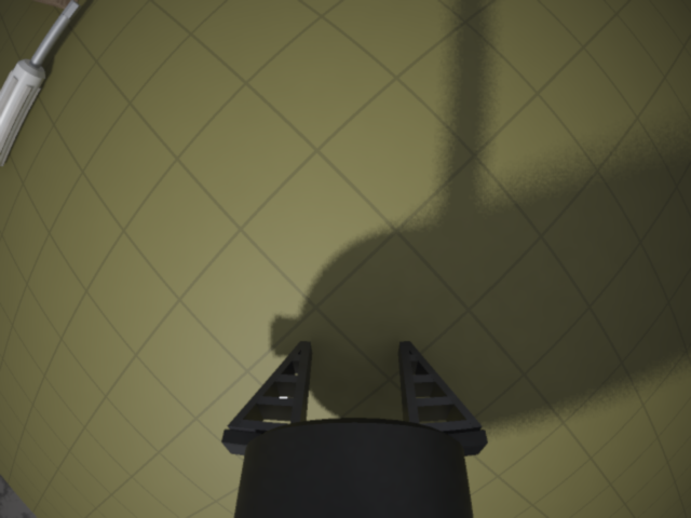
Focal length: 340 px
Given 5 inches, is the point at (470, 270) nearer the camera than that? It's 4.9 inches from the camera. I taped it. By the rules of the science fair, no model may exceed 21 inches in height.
yep
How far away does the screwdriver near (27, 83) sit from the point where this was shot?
4.4 inches
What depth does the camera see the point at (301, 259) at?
5 inches
